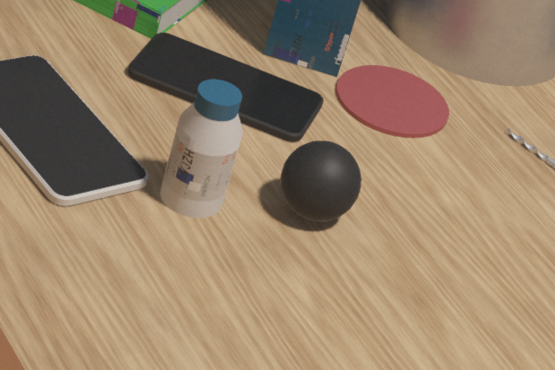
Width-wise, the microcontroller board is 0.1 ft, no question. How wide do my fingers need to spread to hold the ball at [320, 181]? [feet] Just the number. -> 0.2
